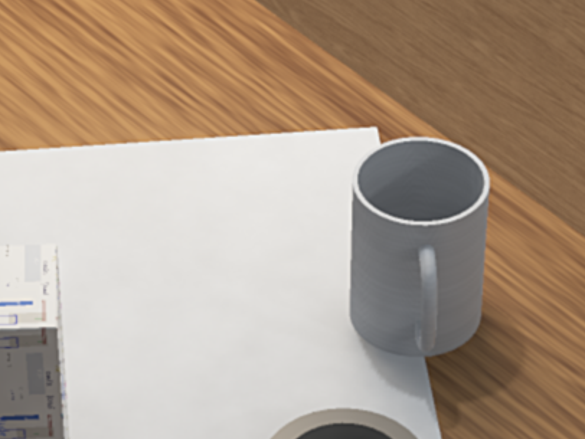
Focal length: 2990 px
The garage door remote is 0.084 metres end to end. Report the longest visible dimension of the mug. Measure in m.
About 0.14 metres.
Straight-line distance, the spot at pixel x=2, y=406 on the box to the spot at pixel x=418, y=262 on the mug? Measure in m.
About 0.31 metres.
